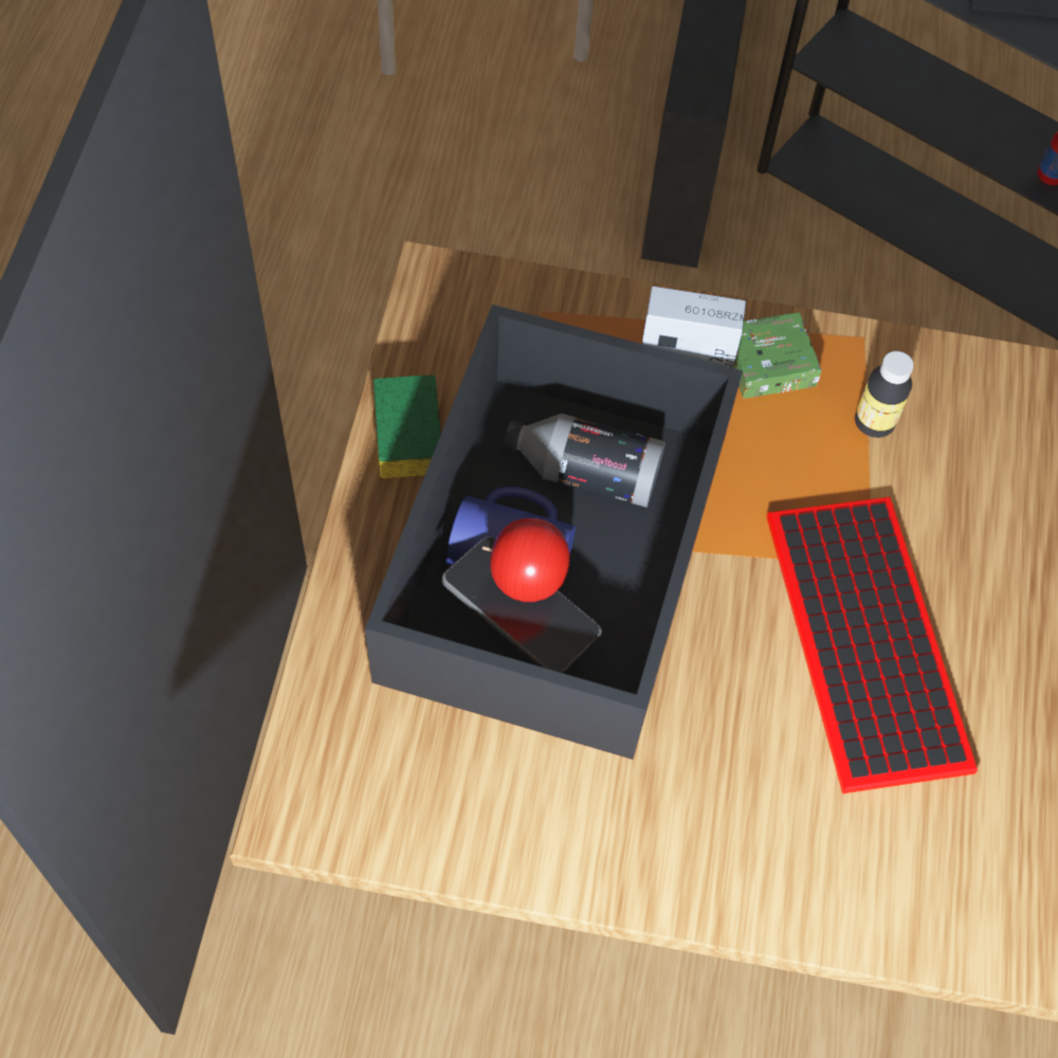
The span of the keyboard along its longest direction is 0.3 metres.
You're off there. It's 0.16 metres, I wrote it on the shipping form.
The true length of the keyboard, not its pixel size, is 0.16 metres.
